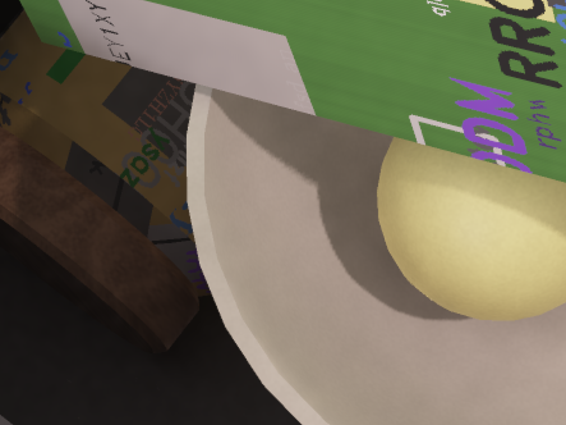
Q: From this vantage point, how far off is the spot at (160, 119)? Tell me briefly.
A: That's 425 millimetres.
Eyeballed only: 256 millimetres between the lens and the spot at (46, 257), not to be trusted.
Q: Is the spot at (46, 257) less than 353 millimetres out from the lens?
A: no
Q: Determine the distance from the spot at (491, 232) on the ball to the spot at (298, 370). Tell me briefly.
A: Roughly 40 millimetres in a straight line.
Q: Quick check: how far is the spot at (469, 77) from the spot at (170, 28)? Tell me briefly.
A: About 55 millimetres.
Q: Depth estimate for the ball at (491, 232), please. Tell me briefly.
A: That's 361 millimetres.
